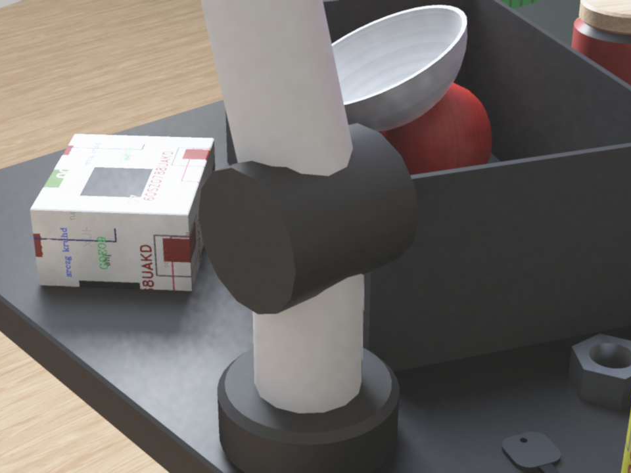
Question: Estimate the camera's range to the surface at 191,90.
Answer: Looks like 3.34 m.

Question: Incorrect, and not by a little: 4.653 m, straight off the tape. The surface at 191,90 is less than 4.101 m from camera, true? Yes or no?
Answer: No.

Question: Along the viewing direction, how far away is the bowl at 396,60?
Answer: It's 1.211 m away.

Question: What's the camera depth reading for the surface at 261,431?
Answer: That's 0.824 m.

